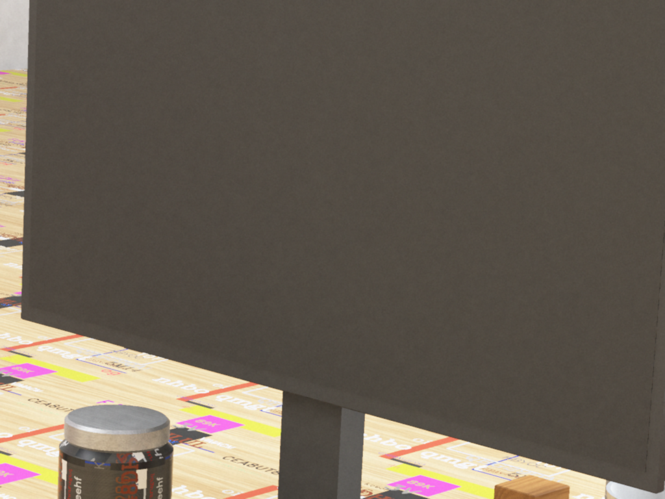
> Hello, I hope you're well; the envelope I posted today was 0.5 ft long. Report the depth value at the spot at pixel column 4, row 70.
14.5 ft.
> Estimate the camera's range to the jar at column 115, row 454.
5.1 ft.
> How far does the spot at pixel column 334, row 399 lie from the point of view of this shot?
5.4 ft.
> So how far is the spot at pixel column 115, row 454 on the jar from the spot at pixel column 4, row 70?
9.7 ft.
